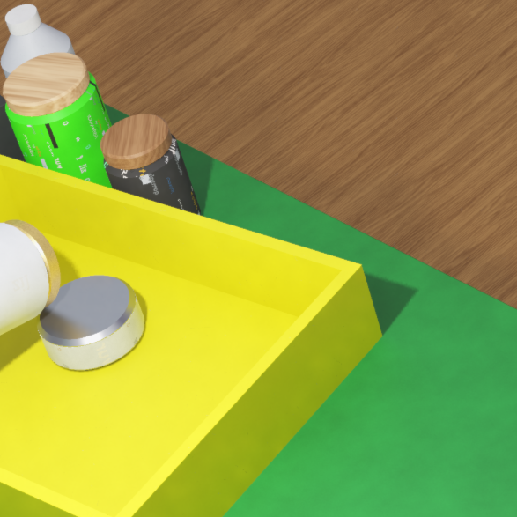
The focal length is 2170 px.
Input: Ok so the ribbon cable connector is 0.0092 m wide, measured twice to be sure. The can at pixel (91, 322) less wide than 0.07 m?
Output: Nope.
